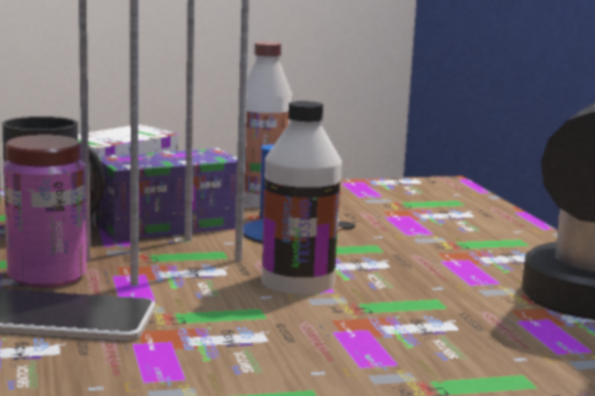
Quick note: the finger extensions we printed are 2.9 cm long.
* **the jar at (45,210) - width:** 6.7 cm
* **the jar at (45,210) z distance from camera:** 85.6 cm
